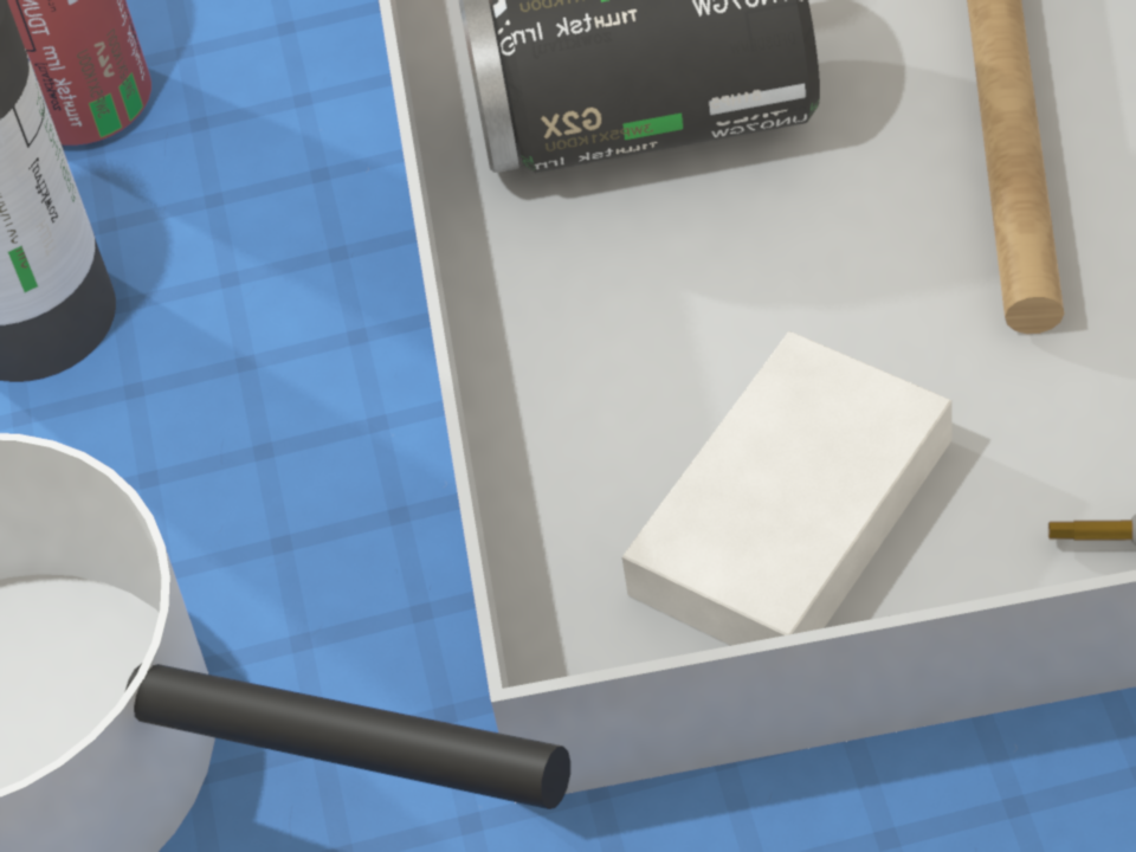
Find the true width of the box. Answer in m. 0.081 m
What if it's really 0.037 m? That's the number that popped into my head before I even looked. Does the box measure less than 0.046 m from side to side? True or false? false
